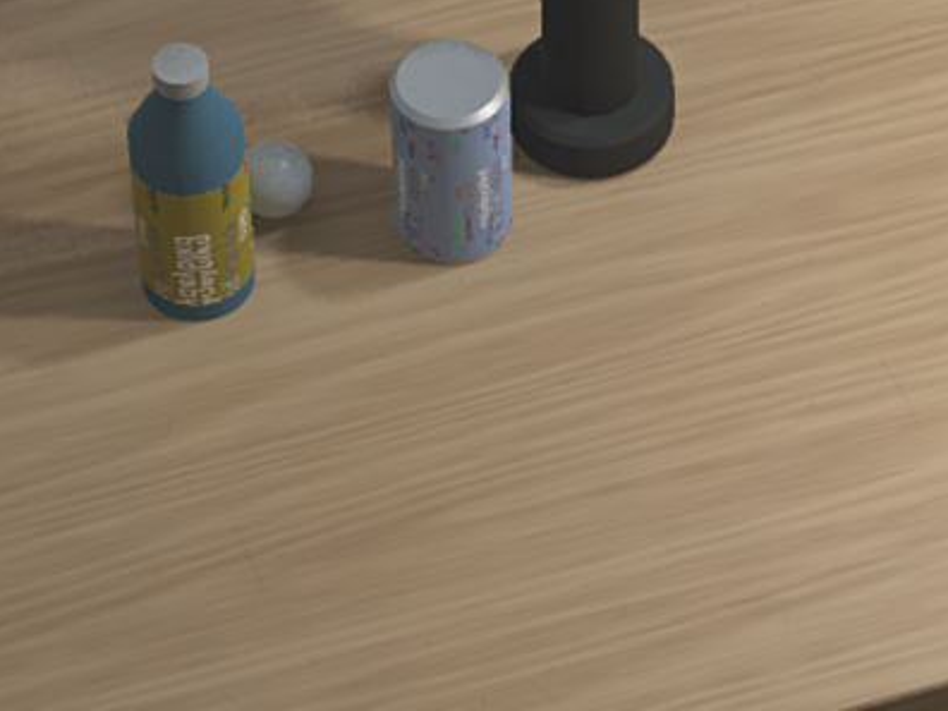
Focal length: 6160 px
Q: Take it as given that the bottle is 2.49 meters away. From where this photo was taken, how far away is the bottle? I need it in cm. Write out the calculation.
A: Distance ≈ 249.0 cm (as stated)
There's nothing to calculate: the depth is 249.0 cm.
